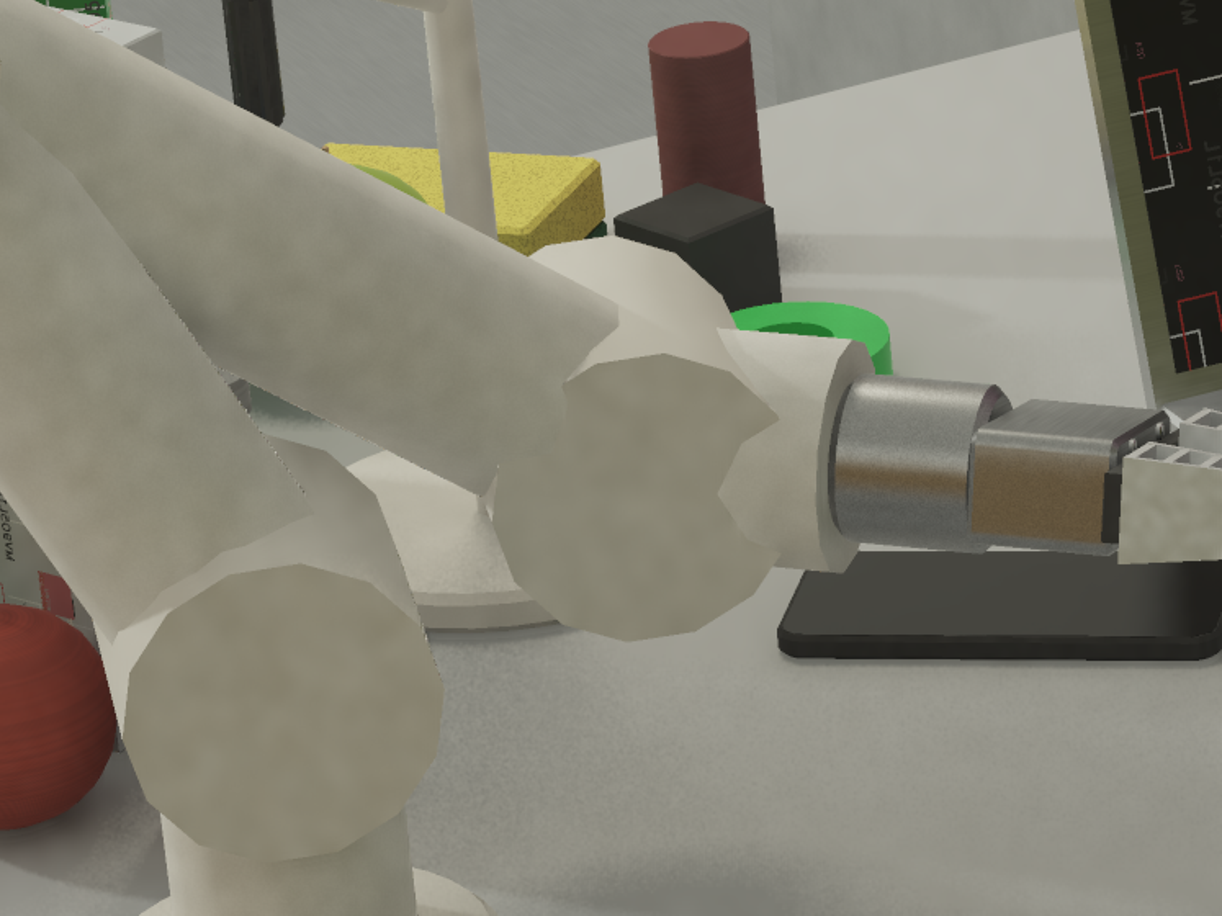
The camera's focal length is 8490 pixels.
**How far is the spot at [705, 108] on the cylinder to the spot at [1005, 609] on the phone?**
The distance is about 0.35m.

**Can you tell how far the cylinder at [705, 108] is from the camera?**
It's roughly 2.97m from the lens.

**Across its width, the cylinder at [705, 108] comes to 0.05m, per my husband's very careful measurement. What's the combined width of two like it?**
It works out to 0.1m.

